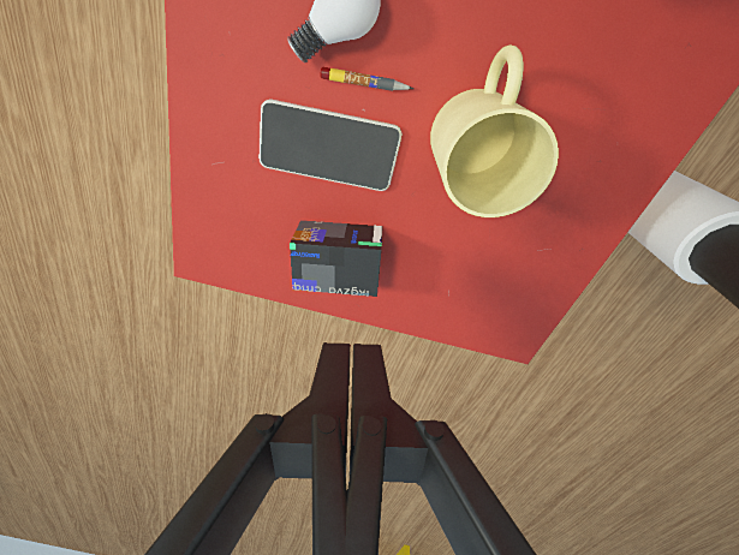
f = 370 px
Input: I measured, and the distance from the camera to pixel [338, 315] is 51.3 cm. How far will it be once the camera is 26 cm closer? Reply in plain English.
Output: That comes to 25.3 cm.
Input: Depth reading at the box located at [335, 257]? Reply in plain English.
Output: The z-distance from the camera to the box located at [335, 257] is 39.1 cm.
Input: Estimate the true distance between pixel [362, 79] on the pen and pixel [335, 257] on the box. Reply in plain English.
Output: In the real scene, pixel [362, 79] on the pen and pixel [335, 257] on the box are separated by 17.5 cm, point to point.
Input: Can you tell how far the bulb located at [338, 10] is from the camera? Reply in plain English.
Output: Relative to the camera, the bulb located at [338, 10] sits at a depth of 27.5 cm.
